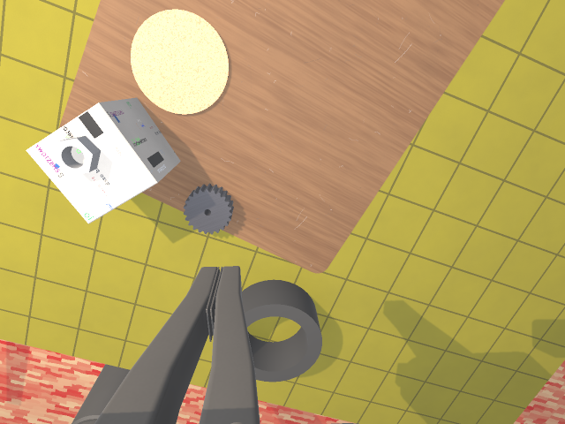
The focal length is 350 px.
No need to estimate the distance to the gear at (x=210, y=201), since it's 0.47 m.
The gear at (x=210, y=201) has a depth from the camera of 0.47 m.
